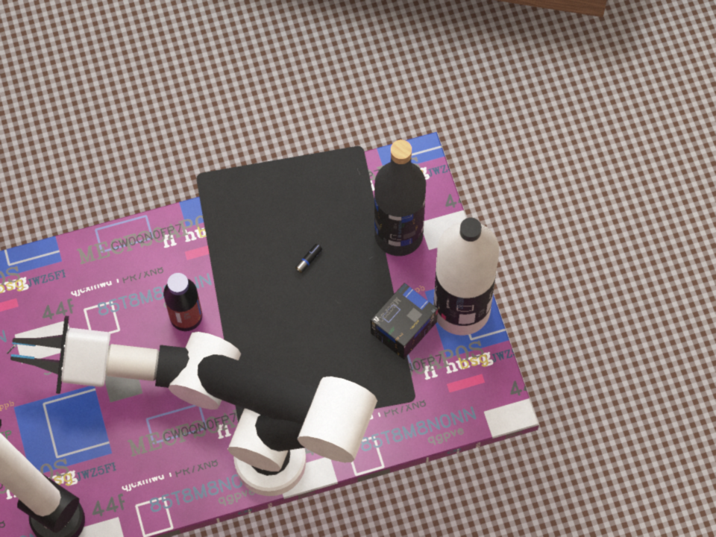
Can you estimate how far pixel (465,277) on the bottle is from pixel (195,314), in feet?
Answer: About 1.4 feet.
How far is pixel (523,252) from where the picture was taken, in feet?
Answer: About 12.7 feet.
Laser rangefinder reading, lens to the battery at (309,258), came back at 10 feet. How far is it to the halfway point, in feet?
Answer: 5 feet.
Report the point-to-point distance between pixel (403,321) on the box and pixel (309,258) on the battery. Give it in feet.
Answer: About 0.6 feet.
